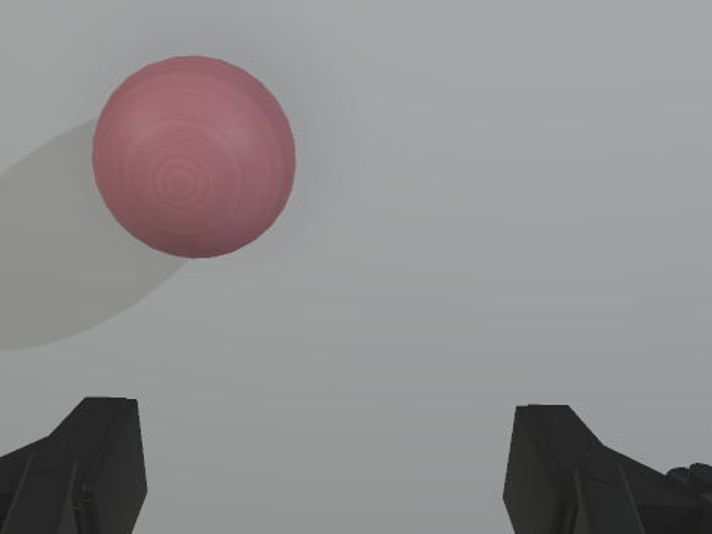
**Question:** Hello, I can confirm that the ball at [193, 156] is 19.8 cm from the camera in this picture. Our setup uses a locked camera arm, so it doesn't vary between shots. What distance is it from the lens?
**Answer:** 19.8 cm

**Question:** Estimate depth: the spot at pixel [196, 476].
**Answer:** 32.8 cm

